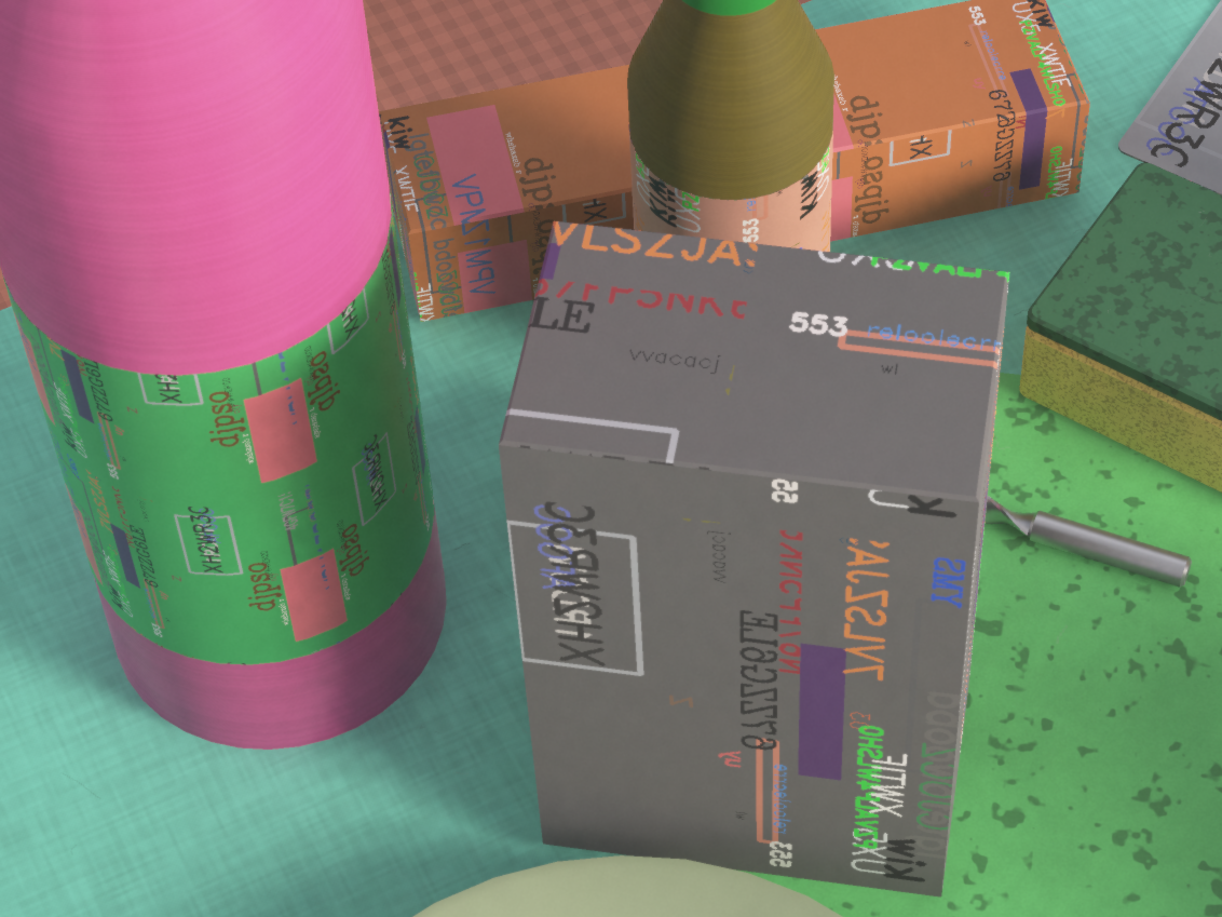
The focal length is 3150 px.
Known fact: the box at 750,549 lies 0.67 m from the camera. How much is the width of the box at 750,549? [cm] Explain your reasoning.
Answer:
Distance ≈ 67.0 cm (your figure)
Endpoints: (508, 532), (978, 584)
Size in the image = √((978 − 508)² + (584 − 532)²) = 473 px
Actual size = distance × size in the image ÷ focal length = 67.0 × 473 ÷ 3150 = 10.1 cm
